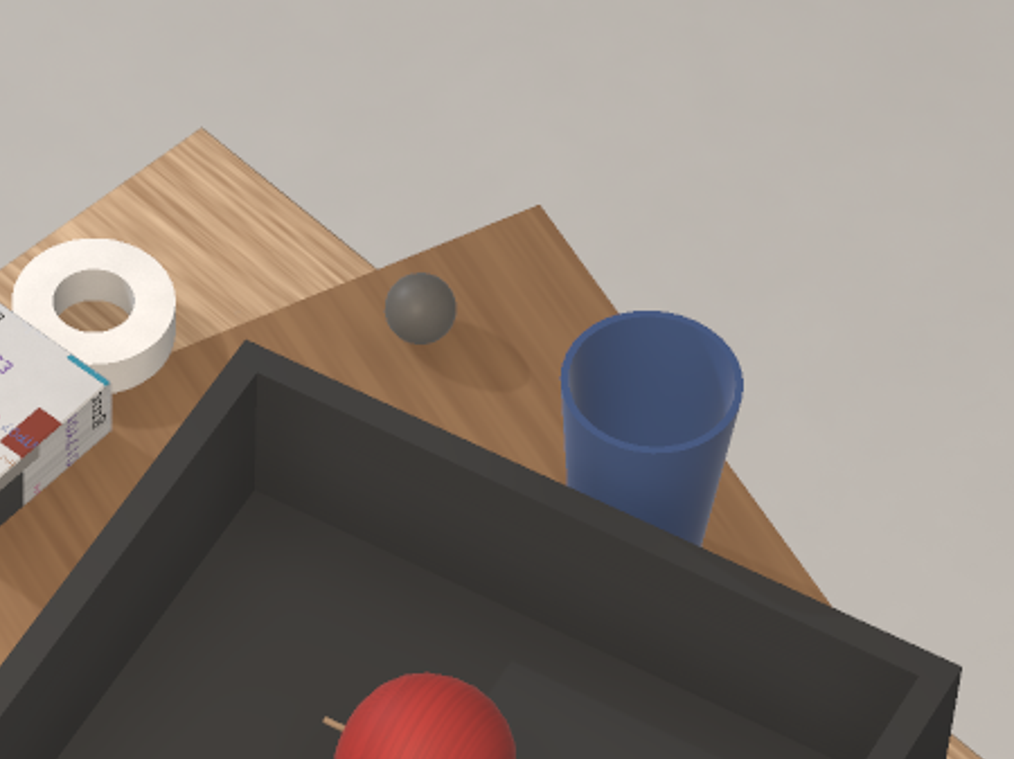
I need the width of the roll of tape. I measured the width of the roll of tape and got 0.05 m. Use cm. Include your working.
True size: about 5.0 cm (as stated)
Answer: 5.0 cm
